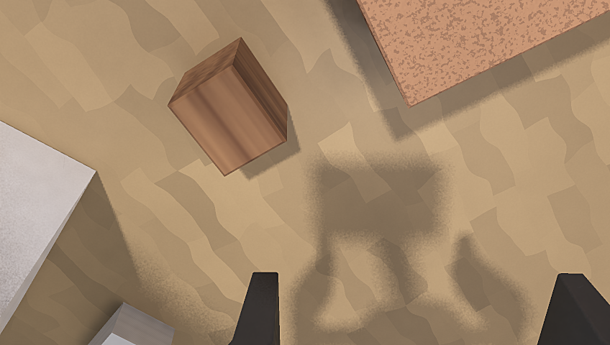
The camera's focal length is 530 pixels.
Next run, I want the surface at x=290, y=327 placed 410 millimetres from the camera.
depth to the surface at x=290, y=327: 280 millimetres
